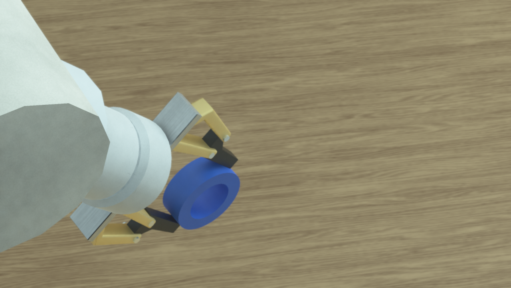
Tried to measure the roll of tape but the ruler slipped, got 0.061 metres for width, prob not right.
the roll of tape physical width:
0.049 metres
